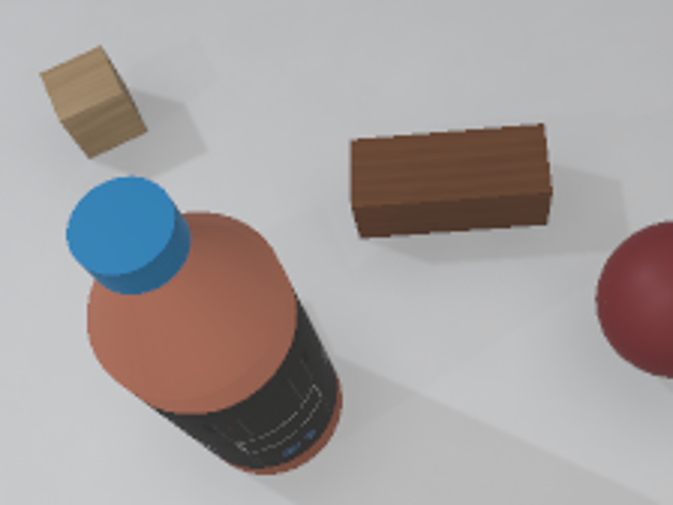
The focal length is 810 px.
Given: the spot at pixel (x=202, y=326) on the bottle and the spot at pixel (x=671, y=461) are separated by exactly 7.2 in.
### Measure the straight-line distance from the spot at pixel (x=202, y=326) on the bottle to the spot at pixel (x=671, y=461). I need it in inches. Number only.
7.2

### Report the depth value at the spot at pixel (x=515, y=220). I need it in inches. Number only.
13

